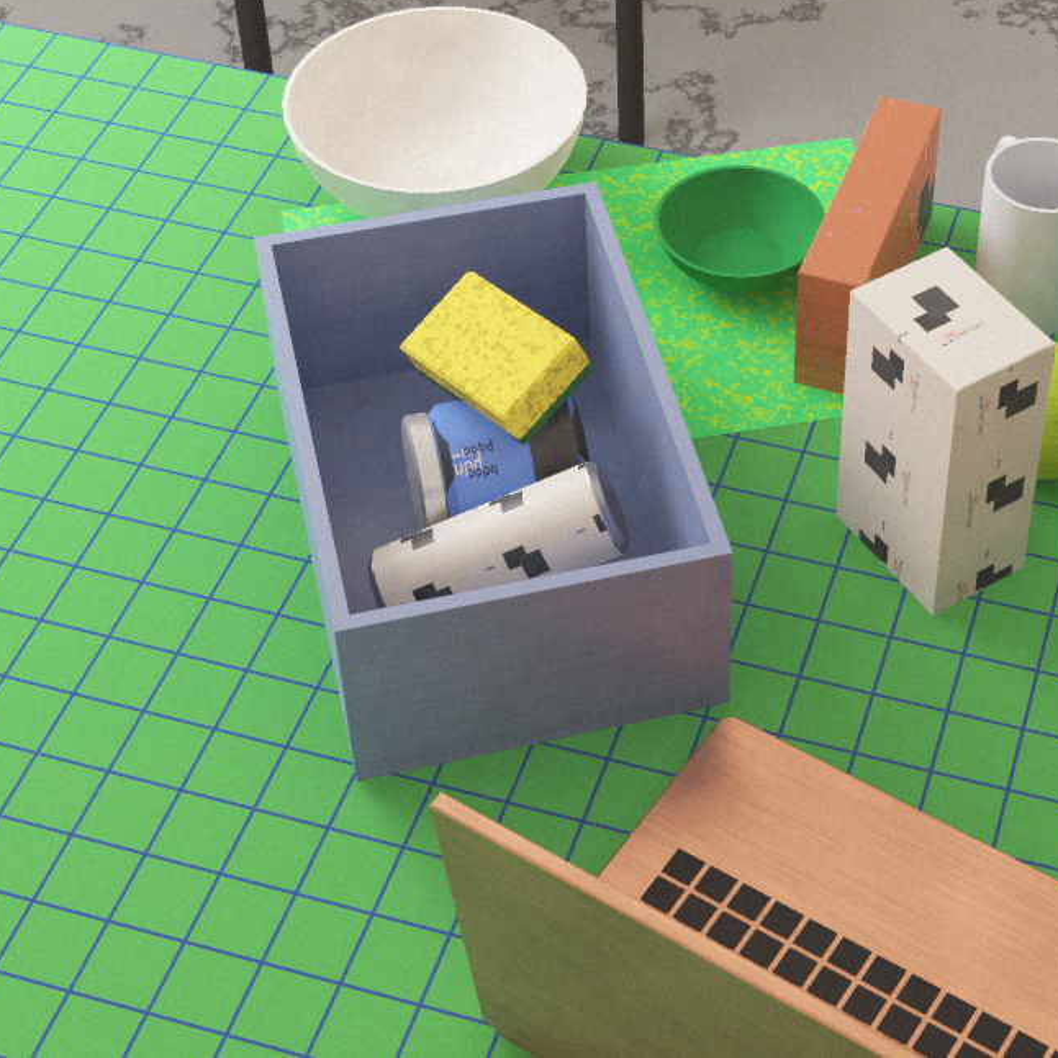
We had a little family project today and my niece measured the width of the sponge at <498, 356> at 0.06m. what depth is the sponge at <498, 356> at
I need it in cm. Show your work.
True span ≈ 6.0 cm (as stated)
Edges: (466, 401), (530, 310)
Span in the image = √((530 - 466)² + (401 - 310)²) = 111 px
Focal length ≈ 2440 px
Distance from the camera = focal length × true span / span in the image = 2440 × 6.0 / 111 = 131.9 cm
